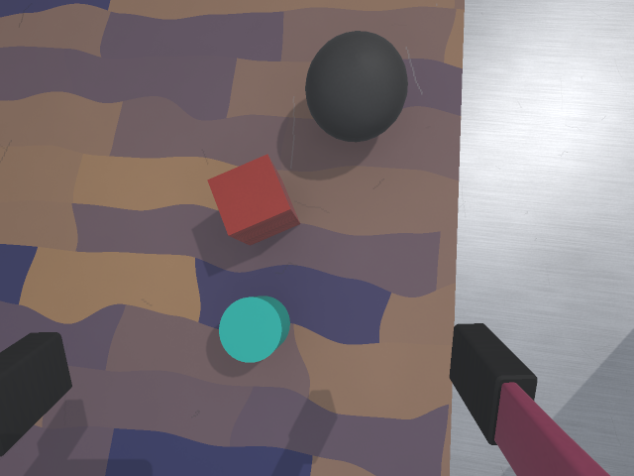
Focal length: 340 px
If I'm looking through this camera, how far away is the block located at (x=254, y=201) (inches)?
5.2 inches

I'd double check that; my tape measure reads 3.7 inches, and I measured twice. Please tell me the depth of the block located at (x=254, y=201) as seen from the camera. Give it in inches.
3.7 inches

